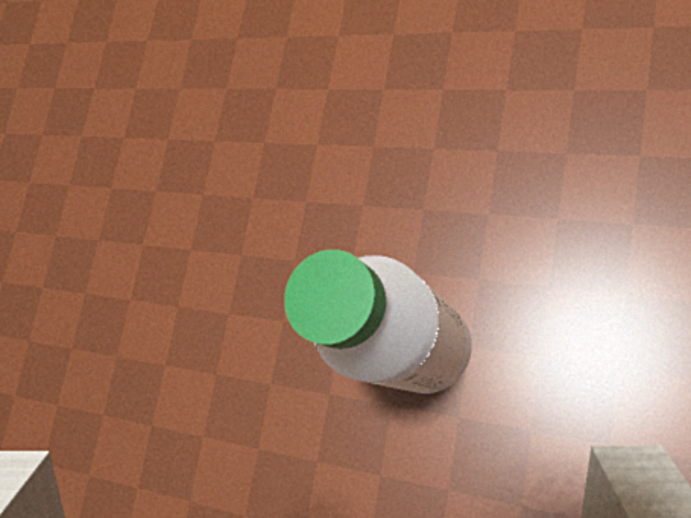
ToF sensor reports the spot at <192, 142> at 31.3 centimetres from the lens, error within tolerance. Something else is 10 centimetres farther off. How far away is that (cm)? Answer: 41.3 centimetres
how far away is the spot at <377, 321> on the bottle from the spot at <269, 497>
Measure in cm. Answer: 13.4 centimetres
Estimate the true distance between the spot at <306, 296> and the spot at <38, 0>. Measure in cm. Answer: 31.6 centimetres
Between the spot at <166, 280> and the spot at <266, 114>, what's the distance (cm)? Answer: 9 centimetres
